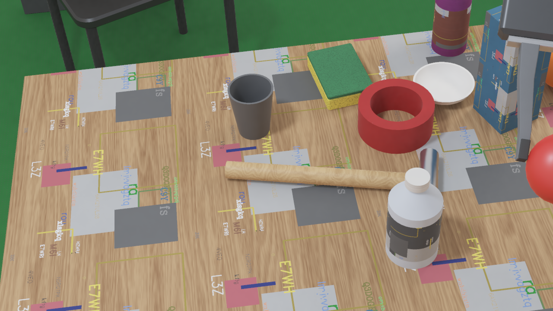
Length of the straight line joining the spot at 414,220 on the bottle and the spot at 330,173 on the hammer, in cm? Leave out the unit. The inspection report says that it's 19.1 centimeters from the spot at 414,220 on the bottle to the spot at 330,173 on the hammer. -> 19.1
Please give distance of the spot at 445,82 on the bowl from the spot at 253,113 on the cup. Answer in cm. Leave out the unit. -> 31.9
